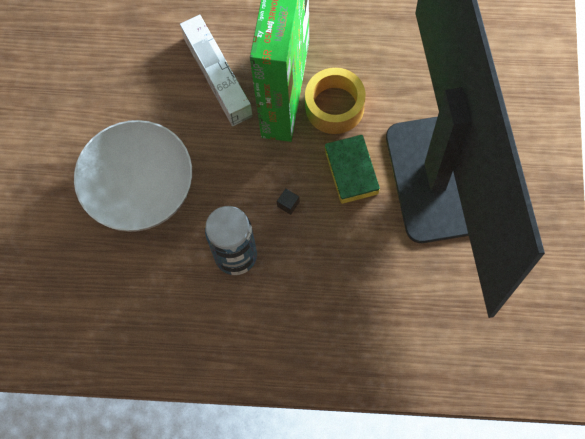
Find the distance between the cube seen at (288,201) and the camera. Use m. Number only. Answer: 1.52
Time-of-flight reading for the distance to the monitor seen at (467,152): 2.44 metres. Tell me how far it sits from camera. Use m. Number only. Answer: 2.44
